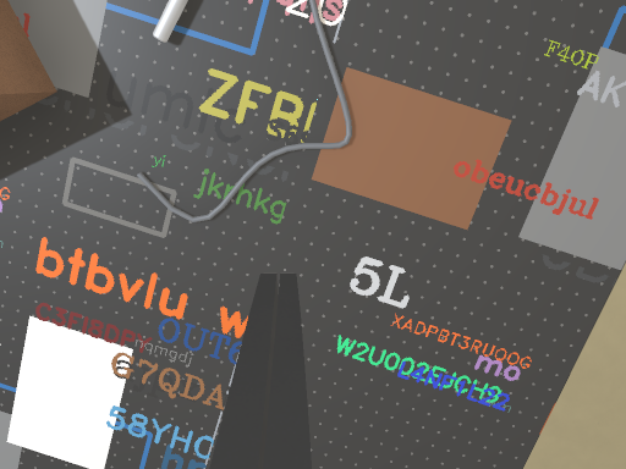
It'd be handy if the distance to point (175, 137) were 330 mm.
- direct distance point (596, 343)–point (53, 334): 1120 mm
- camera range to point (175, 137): 388 mm
